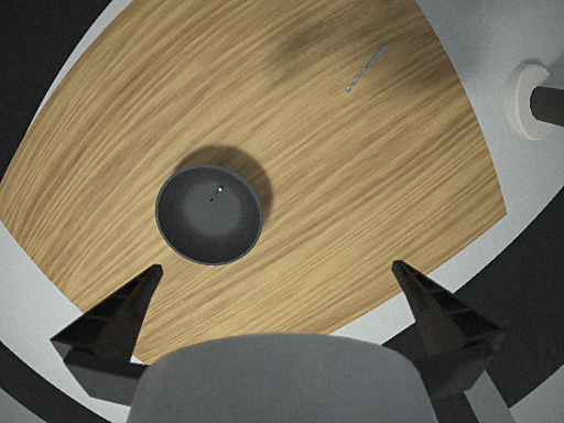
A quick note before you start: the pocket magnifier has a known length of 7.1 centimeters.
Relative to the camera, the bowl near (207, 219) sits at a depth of 28.2 centimeters.
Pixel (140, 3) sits 19.9 centimeters from the camera.
